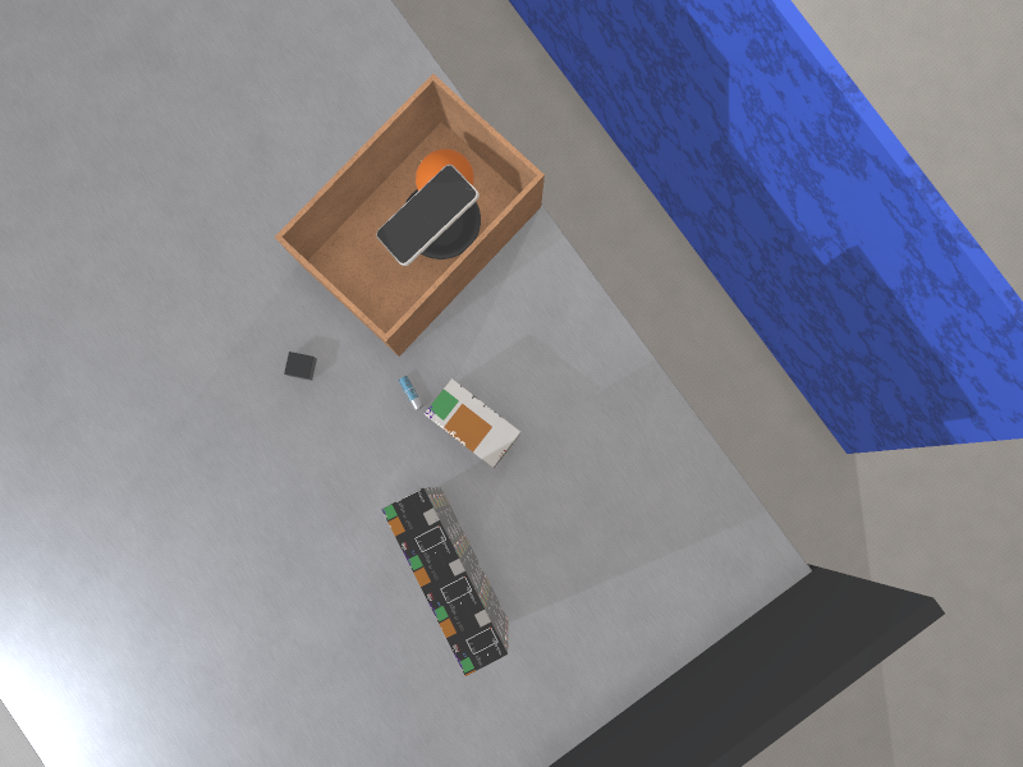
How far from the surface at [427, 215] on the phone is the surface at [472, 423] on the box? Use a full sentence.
From the surface at [472, 423] on the box to the surface at [427, 215] on the phone it is 0.29 metres.
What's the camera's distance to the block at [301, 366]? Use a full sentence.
Measured from the camera, the block at [301, 366] is 1.56 metres away.
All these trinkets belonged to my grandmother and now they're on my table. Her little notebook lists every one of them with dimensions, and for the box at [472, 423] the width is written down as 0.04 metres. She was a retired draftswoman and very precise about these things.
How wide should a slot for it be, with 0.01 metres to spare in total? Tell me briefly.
That comes to 0.05 metres.
